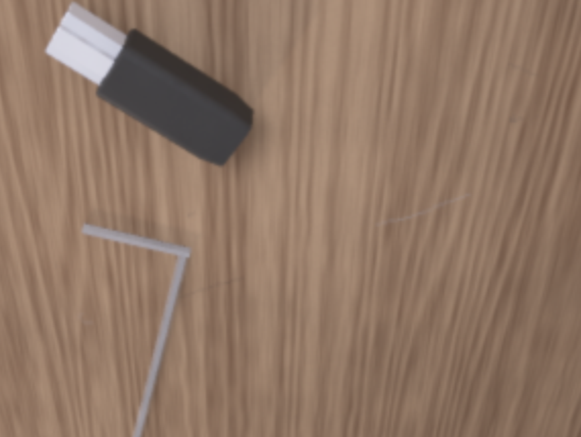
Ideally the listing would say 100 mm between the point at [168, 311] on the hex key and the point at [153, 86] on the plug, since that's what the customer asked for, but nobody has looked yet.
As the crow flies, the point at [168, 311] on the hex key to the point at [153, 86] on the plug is 78 mm.
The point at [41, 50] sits 226 mm from the camera.
